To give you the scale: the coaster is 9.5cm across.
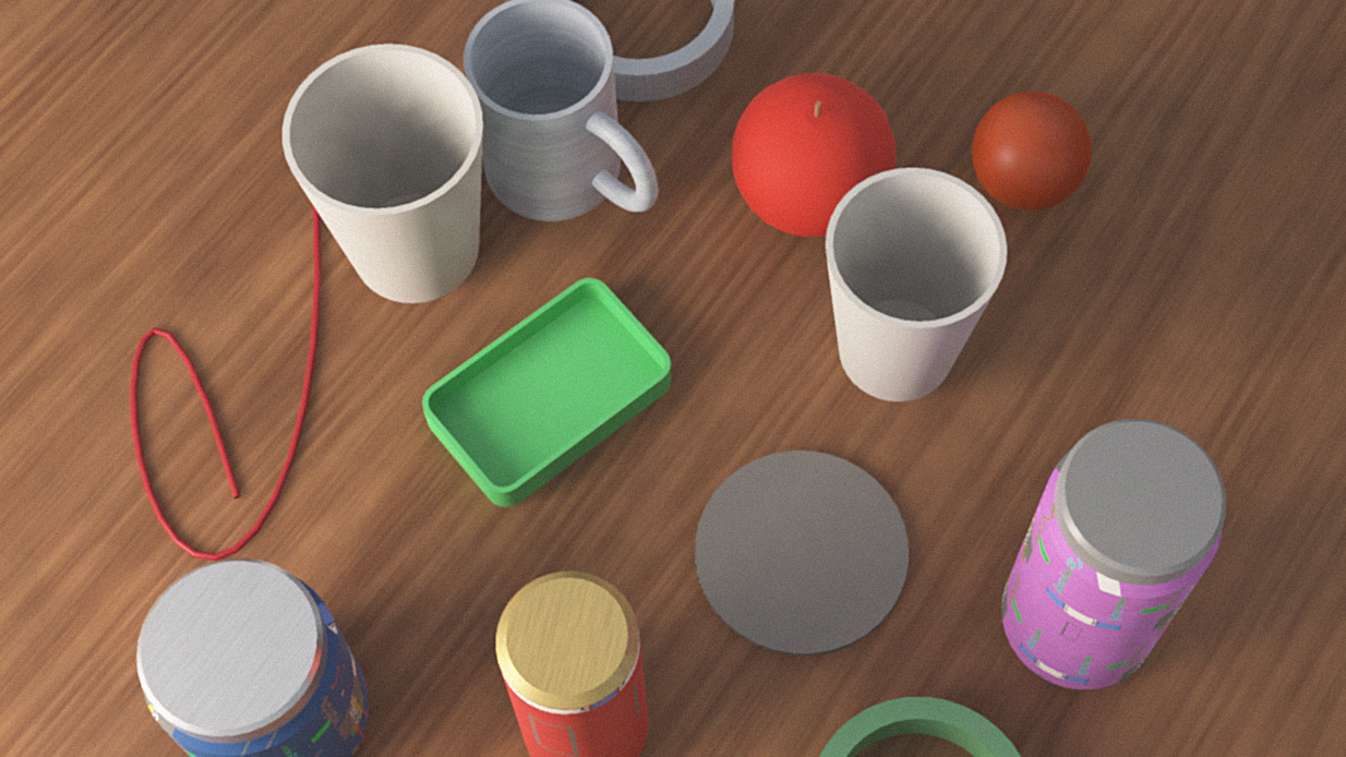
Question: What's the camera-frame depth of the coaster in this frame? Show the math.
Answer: True size = 9.5 cm (as stated)
Opposite edges: (695, 553), (908, 553)
Apparent size = 908 - 695 = 213 px
Focal length ~ 2020 px
Depth = focal length * true size / apparent size = 2020 * 9.5 / 213 = 90.1 cm
